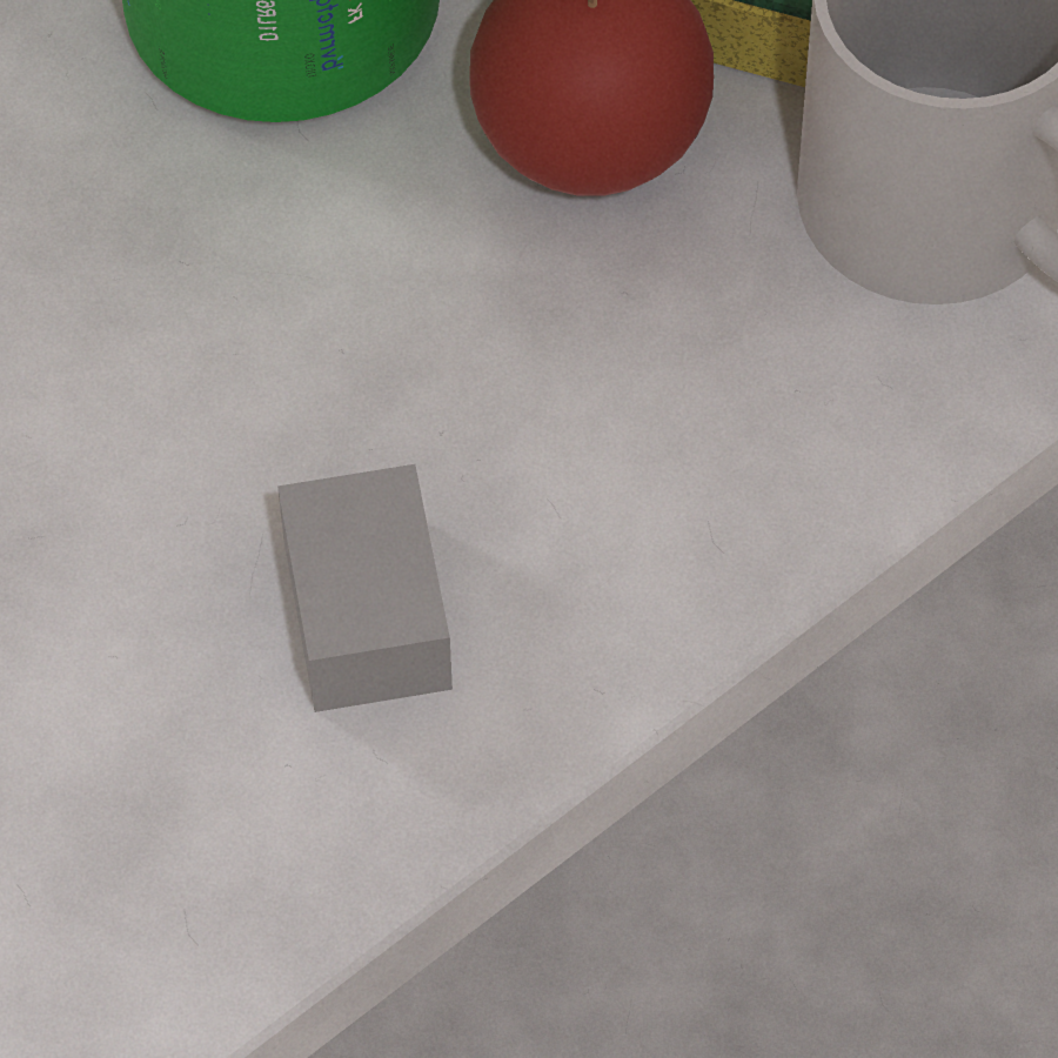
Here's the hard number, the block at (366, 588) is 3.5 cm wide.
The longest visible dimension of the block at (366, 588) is 5.7 cm.
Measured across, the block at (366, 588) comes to 3.5 cm.
